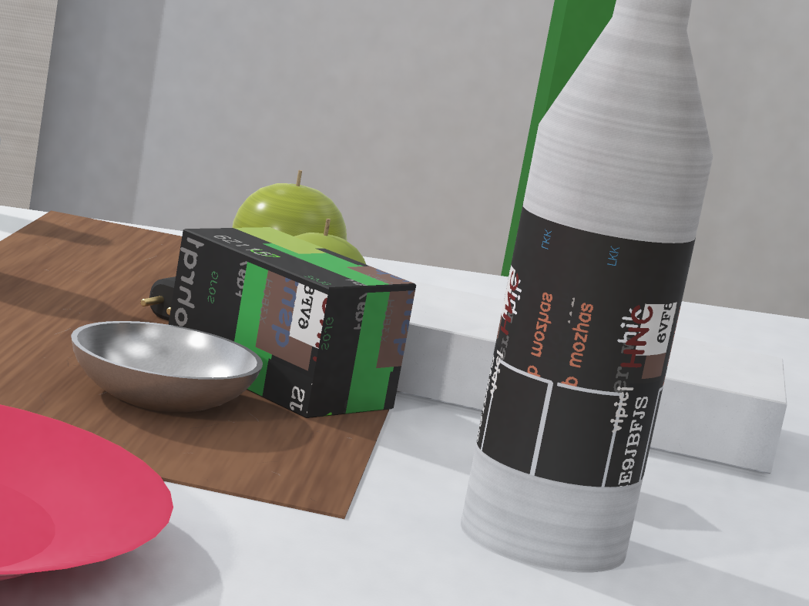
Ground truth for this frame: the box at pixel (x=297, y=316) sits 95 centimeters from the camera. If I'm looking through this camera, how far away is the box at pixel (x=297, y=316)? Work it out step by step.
Depth ~ 95.0 cm (your figure)
Answer: 95.0 cm
